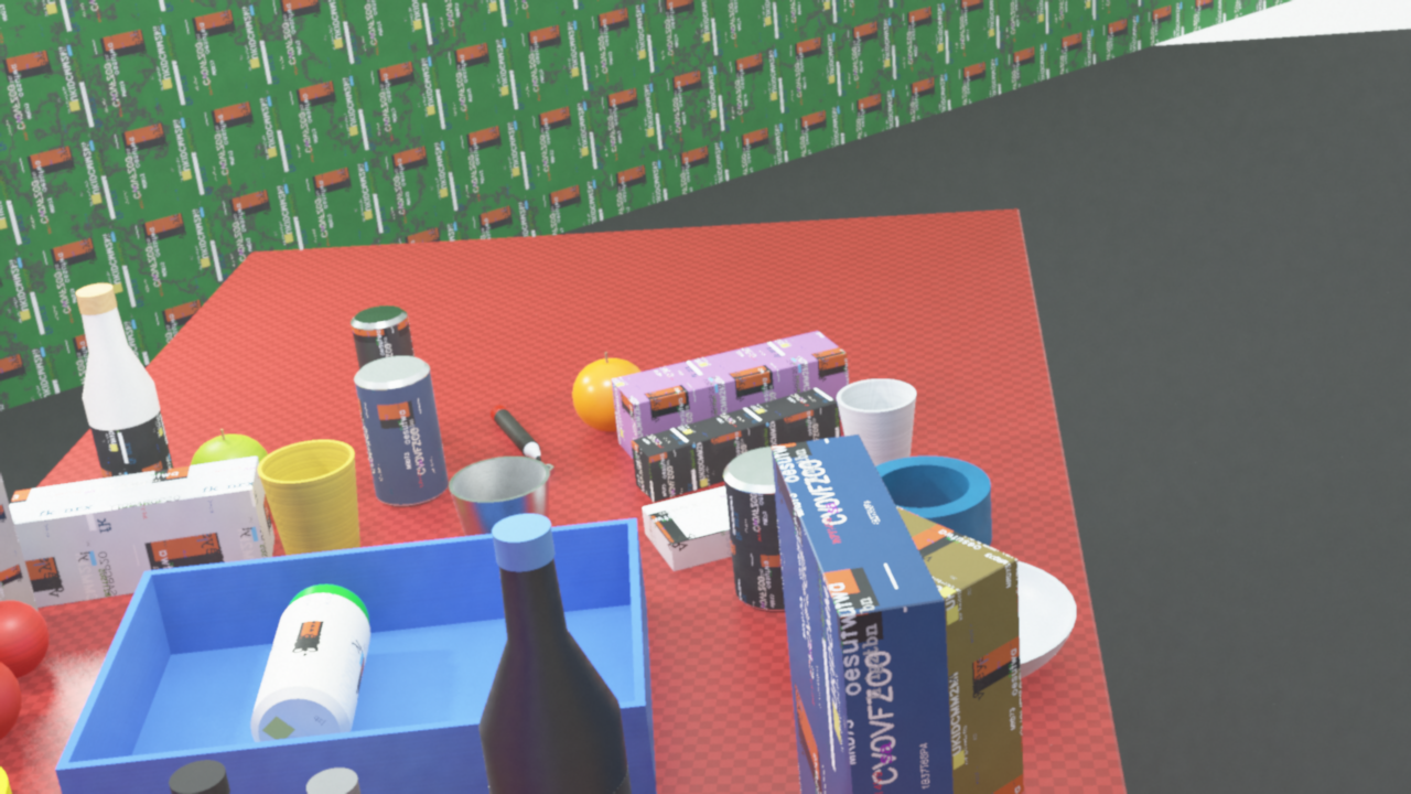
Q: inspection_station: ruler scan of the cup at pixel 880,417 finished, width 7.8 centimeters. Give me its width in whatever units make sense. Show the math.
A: Physical span = 7.8 cm (as stated)
There's nothing to calculate: the width is 7.8 cm.
